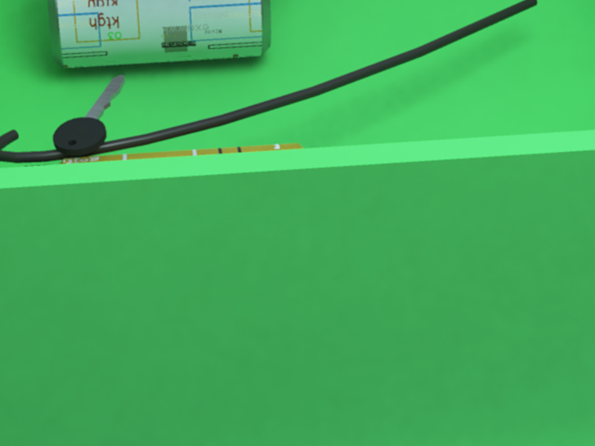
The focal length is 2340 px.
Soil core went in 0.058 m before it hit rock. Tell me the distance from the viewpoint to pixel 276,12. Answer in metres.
1.237
